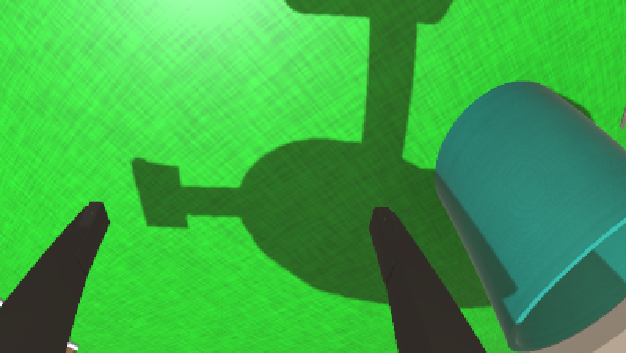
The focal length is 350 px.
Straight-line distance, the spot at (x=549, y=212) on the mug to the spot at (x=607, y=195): 0.019 meters.
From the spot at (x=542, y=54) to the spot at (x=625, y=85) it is 0.075 meters.
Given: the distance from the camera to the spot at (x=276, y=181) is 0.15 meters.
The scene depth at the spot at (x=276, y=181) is 0.15 meters.
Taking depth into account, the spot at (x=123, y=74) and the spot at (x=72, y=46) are 0.024 meters apart.
